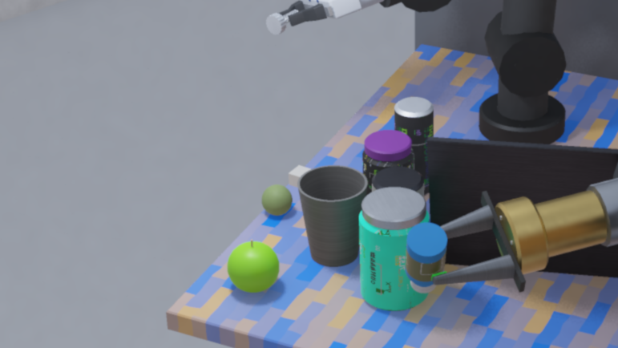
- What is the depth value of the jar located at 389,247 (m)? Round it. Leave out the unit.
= 1.9
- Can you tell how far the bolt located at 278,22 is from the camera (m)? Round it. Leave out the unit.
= 2.2
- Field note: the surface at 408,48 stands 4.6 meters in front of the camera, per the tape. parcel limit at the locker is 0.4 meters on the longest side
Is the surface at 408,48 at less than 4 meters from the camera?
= no
